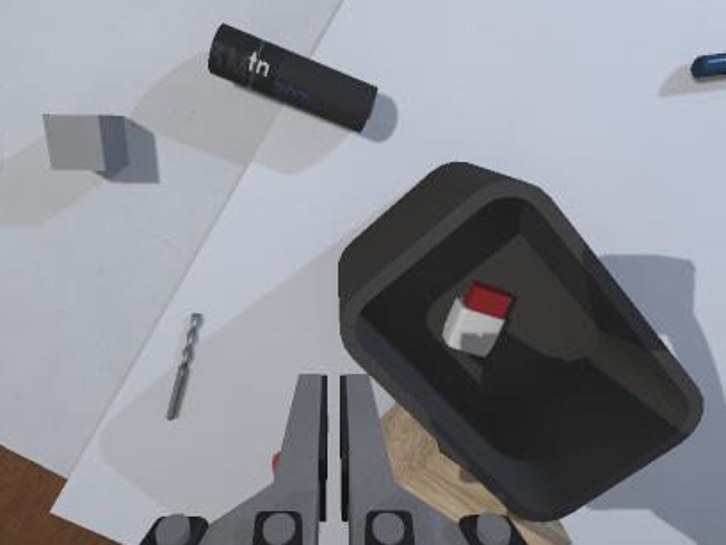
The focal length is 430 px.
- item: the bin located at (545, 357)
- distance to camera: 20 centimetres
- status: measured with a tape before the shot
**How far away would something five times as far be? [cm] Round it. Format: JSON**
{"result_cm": 100}

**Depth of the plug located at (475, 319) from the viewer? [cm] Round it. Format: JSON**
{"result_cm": 18}

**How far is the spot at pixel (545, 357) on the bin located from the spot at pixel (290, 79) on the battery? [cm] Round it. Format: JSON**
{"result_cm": 16}

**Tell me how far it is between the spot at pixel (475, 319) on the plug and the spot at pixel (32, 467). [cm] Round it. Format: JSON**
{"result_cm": 121}

